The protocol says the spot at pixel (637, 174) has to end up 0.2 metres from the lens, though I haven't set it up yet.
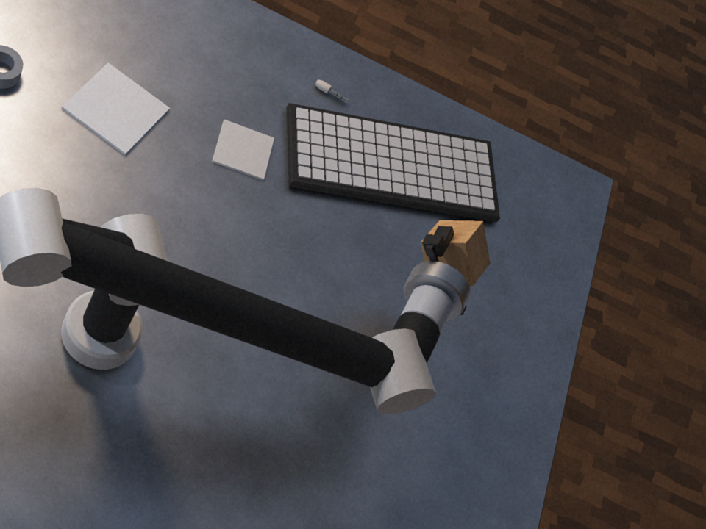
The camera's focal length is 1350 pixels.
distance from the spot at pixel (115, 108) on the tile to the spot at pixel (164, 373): 0.4 metres.
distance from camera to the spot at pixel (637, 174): 3.2 metres.
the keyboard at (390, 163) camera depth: 1.8 metres.
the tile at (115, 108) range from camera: 1.7 metres.
